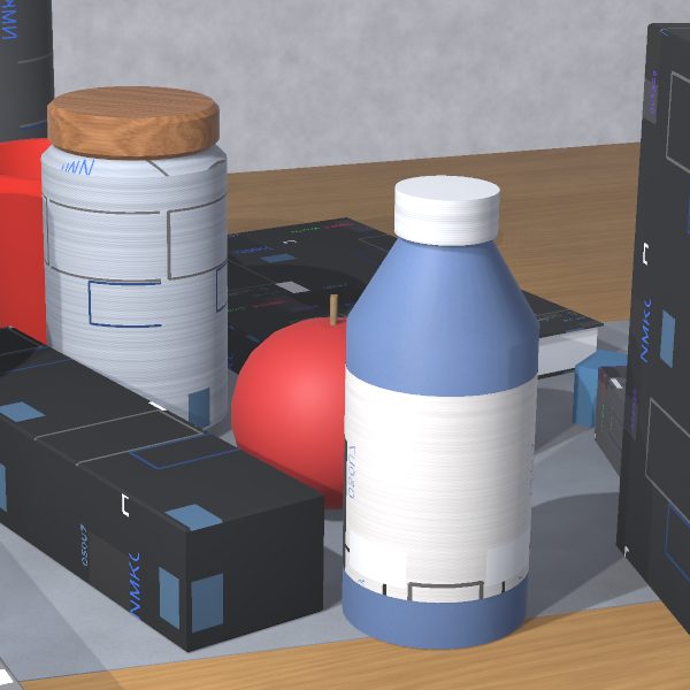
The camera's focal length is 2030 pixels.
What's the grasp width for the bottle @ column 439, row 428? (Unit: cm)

5.5

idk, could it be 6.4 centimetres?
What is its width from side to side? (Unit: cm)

5.5

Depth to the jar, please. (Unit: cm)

70.9

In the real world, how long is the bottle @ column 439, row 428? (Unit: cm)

13.8

